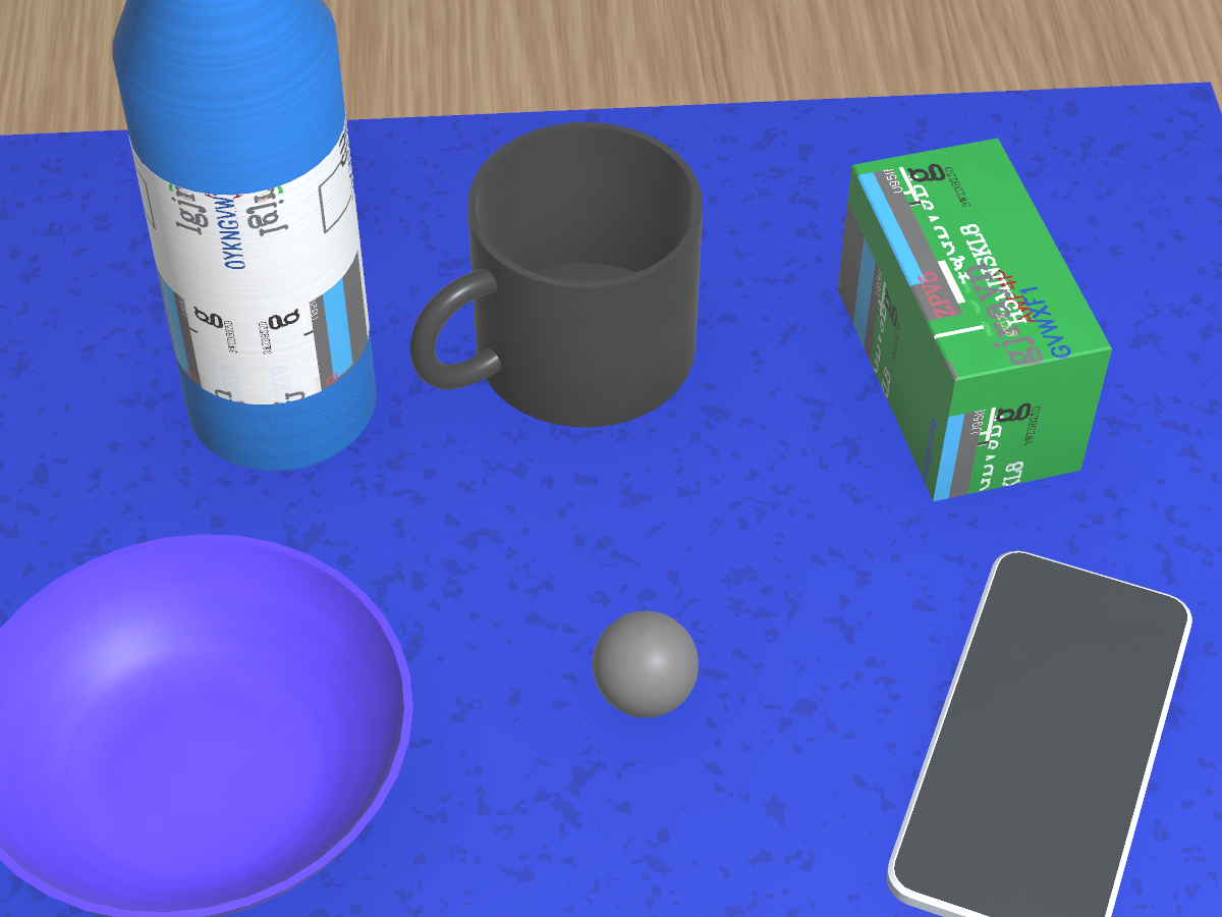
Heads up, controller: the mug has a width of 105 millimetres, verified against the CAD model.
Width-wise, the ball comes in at 41 millimetres.
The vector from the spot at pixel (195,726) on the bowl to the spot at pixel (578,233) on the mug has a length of 295 millimetres.
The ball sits 889 millimetres from the camera.
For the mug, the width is 105 millimetres.
